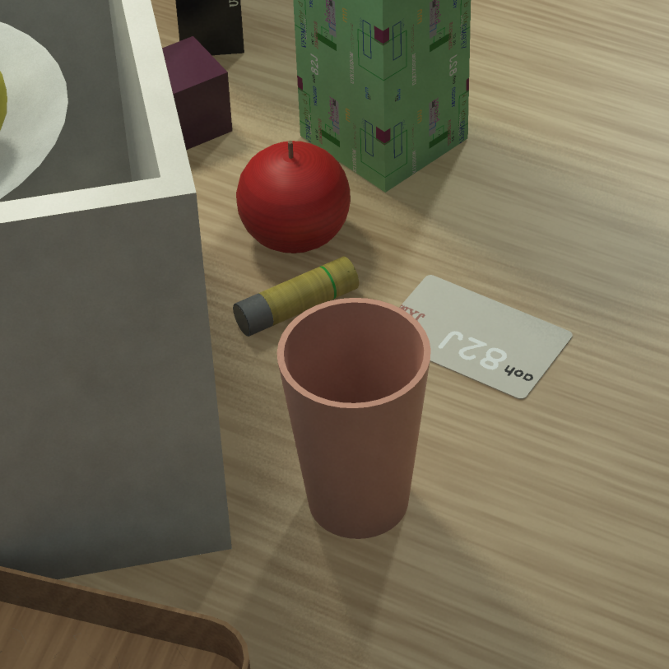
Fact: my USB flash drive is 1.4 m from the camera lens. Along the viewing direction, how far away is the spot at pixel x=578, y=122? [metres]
1.17 m.
